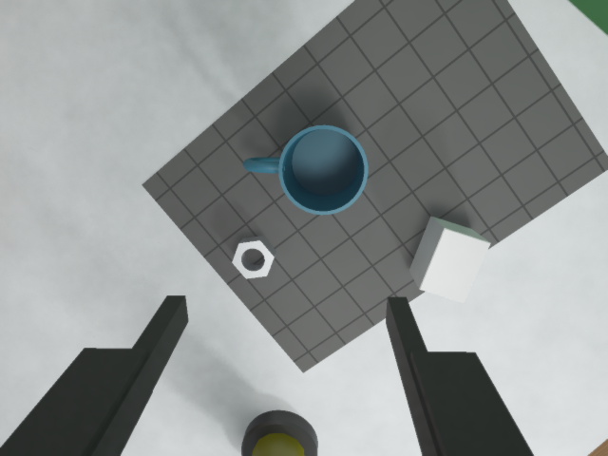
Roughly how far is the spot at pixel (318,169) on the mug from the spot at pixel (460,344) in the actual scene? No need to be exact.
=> Around 25 cm
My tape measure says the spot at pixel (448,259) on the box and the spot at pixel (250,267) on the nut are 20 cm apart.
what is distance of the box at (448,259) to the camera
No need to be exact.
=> Around 38 cm
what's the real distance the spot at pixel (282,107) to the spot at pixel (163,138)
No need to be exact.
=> Around 13 cm
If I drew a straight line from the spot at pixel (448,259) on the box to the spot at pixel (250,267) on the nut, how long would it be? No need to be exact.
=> 20 cm
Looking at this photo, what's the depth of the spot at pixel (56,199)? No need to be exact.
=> Around 45 cm
